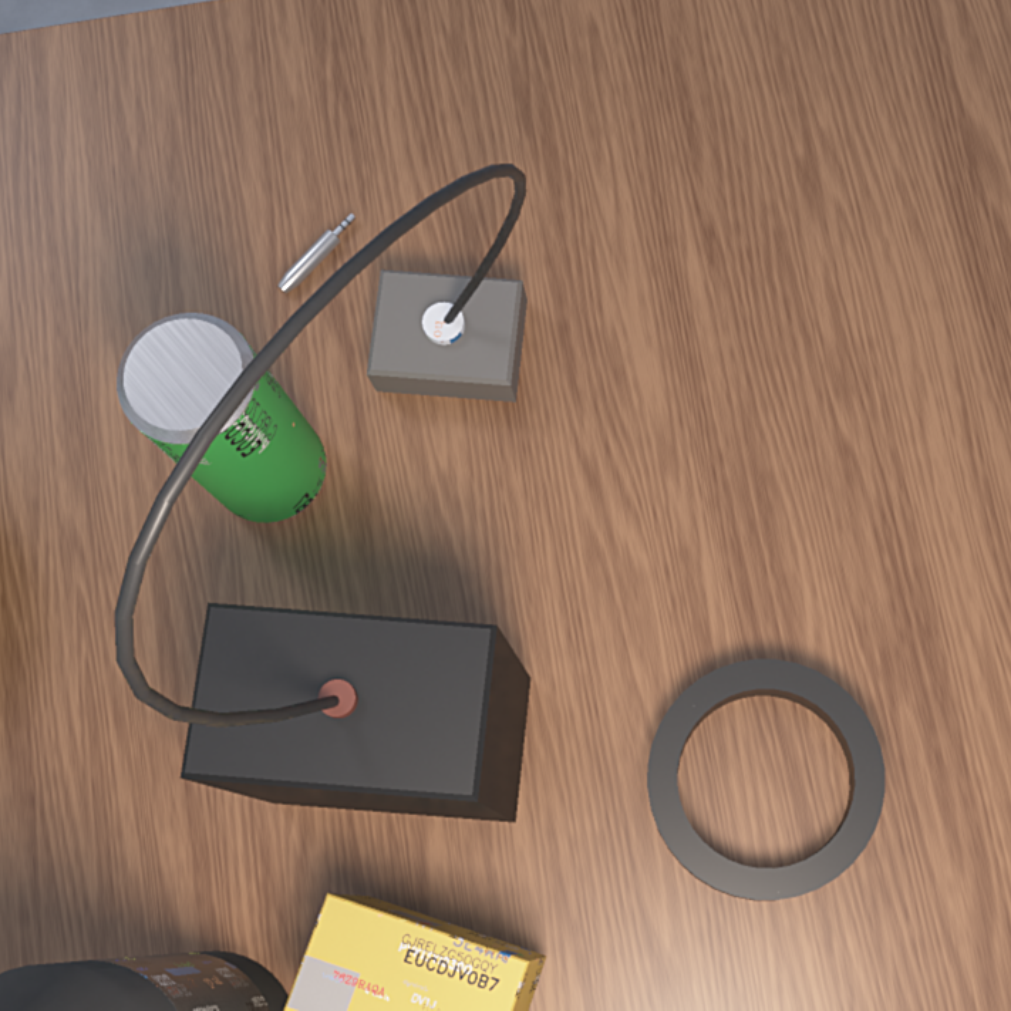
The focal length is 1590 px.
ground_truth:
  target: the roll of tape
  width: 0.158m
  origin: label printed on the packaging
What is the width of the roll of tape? 0.158m
